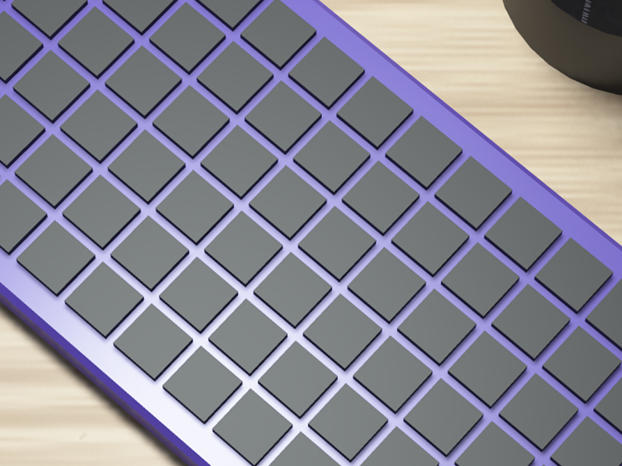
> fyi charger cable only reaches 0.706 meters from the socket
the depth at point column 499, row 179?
The z-distance from the camera to point column 499, row 179 is 0.84 meters.
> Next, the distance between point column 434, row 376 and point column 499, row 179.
The Euclidean distance from point column 434, row 376 to point column 499, row 179 measures 0.062 meters.
